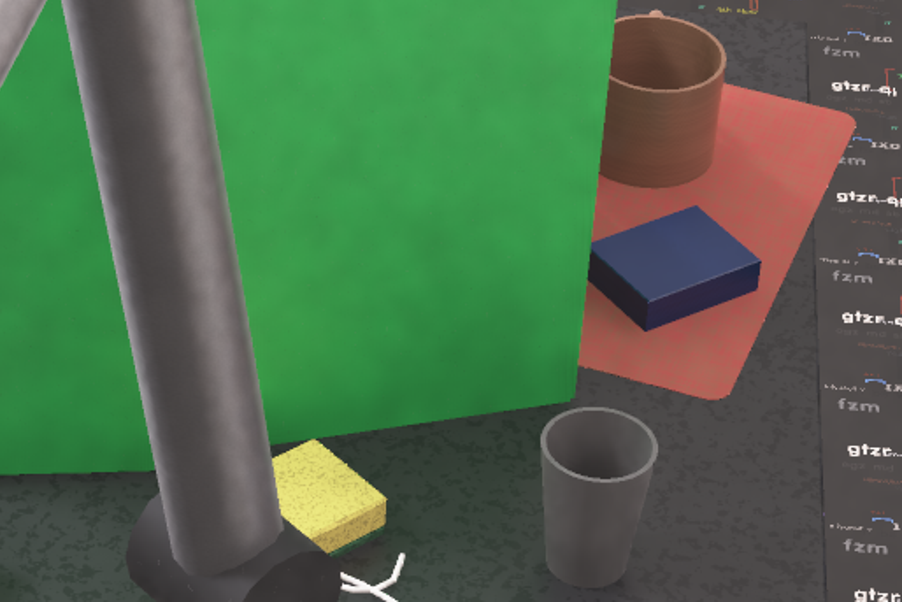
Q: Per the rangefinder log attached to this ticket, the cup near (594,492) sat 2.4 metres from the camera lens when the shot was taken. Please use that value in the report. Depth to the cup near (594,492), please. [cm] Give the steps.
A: Distance from the camera = 240.0 cm (from the question)
So the depth is 240.0 cm.
